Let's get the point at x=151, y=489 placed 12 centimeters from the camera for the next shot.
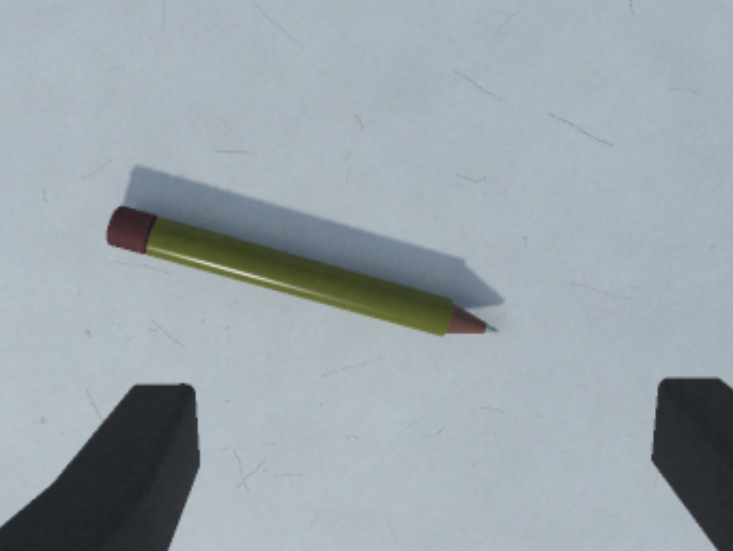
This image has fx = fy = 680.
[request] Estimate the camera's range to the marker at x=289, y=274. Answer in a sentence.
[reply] In camera coordinates, the marker at x=289, y=274 has a depth of 20.2 centimeters.
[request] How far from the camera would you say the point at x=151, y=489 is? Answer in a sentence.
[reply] In camera coordinates, the point at x=151, y=489 has a depth of 7.9 centimeters.
